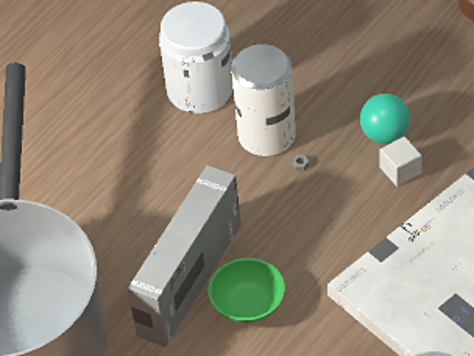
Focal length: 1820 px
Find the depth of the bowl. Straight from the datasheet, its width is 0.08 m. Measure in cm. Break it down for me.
Real size = 8.0 cm (from the question)
Endpoints: (209, 290), (282, 290)
Apparent size = 282 − 209 = 73 px
Depth = focal length × real size ÷ apparent size = 1820 × 8.0 ÷ 73 = 199.5 cm
